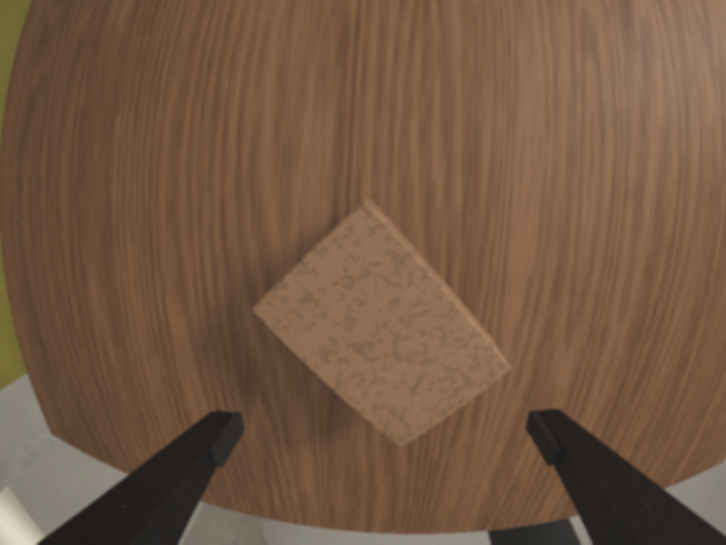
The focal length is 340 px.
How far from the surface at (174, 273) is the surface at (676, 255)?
Around 277 mm, point to point.
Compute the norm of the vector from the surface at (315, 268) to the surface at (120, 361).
About 165 mm, straight-line.
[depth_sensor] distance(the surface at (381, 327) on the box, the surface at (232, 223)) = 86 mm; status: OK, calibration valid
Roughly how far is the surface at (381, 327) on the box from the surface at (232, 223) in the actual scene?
I get 86 mm.
